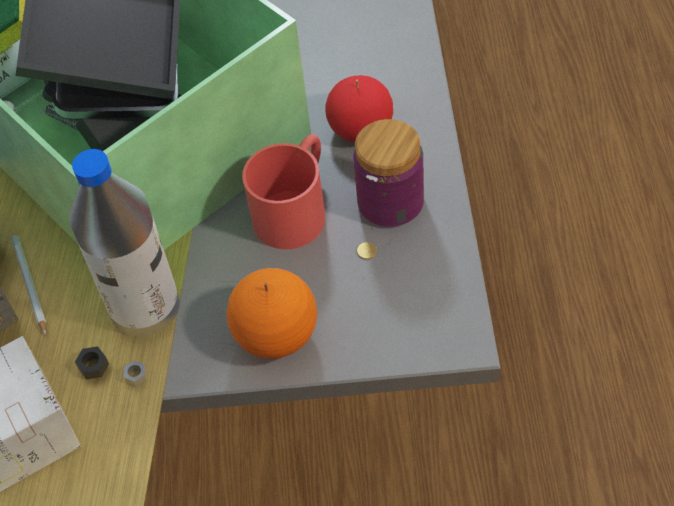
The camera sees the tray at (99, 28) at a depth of 43.8 inches.
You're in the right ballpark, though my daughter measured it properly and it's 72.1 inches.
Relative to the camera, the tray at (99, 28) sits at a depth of 72.1 inches.
